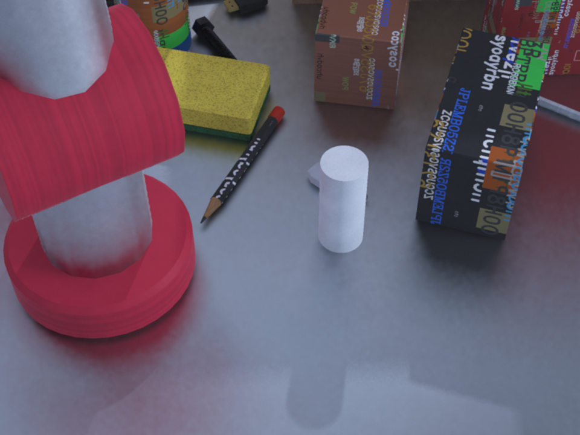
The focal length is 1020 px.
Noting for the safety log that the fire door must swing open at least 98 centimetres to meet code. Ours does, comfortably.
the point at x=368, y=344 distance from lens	69 centimetres
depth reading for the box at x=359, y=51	79 centimetres
